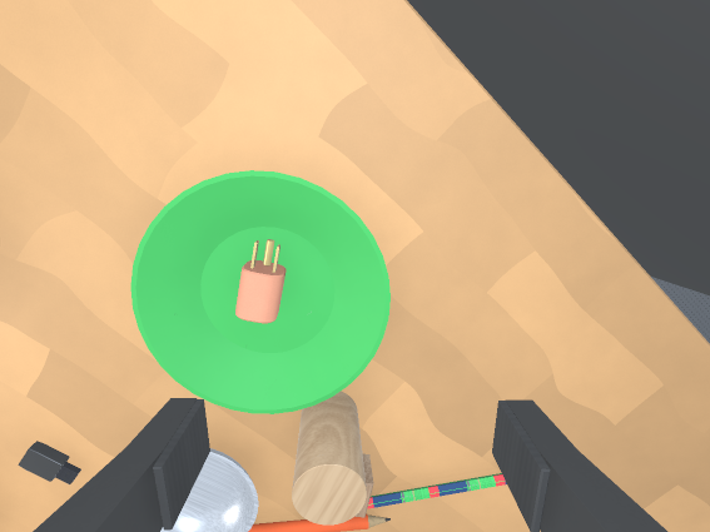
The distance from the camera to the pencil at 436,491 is 288 mm.
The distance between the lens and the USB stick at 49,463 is 259 mm.
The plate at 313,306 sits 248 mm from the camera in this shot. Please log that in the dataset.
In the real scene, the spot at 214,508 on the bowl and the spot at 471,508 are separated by 203 mm, point to point.
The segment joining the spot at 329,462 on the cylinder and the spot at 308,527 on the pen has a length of 132 mm.
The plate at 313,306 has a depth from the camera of 248 mm.
